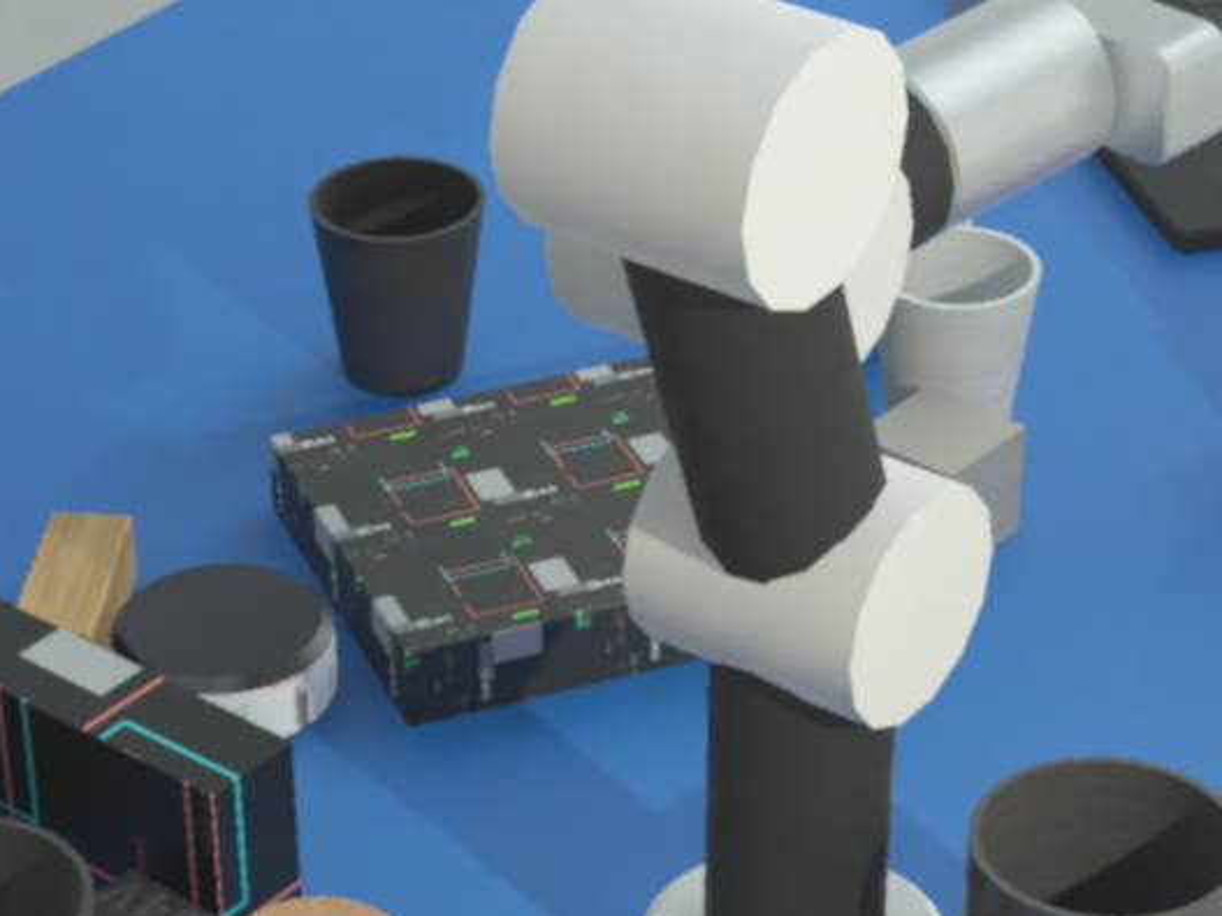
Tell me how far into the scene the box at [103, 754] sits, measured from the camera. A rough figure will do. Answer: about 1.4 m
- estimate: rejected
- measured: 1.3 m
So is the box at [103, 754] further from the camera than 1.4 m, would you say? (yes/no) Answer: no
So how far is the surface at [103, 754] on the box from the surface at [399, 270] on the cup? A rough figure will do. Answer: about 0.3 m
